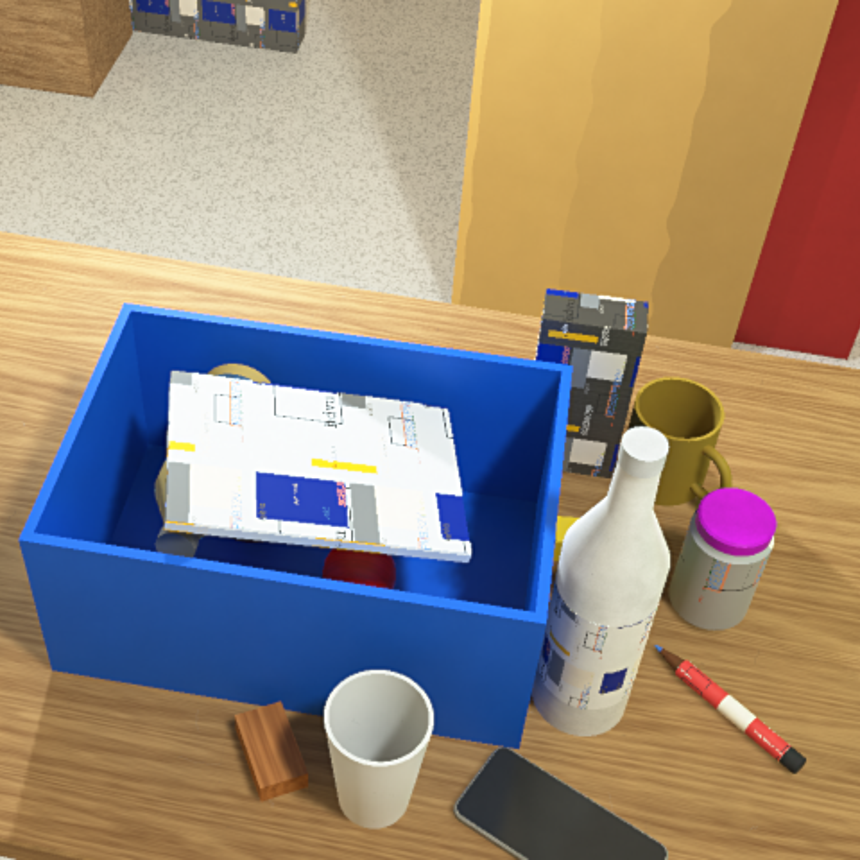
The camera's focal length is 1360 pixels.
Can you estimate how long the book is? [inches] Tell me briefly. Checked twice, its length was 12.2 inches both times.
Along its longest axis, the book measures 12.2 inches.
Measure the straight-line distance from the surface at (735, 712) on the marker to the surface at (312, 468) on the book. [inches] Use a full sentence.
The surface at (735, 712) on the marker and the surface at (312, 468) on the book are 20.3 inches apart.
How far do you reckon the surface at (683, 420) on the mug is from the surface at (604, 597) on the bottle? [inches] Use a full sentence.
Between the surface at (683, 420) on the mug and the surface at (604, 597) on the bottle, the distance is 19.1 inches.
